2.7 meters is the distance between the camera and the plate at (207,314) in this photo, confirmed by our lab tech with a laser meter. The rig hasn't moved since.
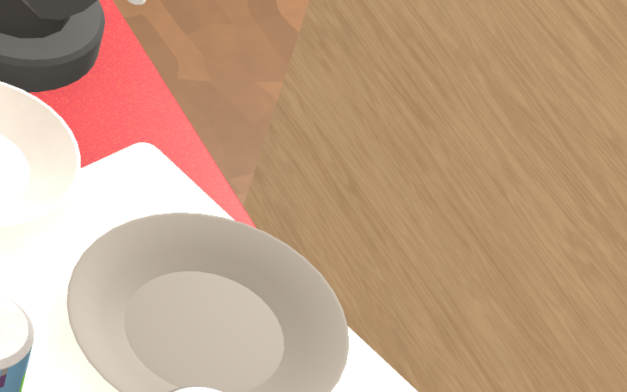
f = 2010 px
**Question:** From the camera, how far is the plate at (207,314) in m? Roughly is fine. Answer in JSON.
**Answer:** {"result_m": 2.7}

